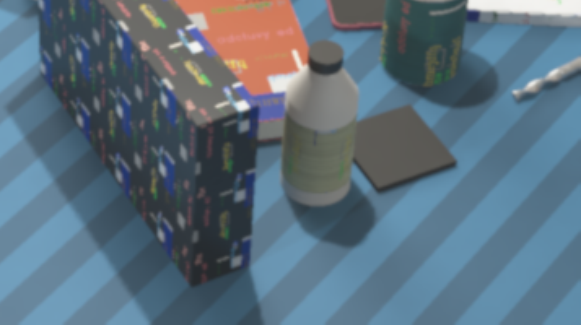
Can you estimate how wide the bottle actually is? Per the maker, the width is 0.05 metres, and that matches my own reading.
0.05 metres
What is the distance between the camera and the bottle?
1.52 metres
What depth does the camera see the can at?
1.62 metres
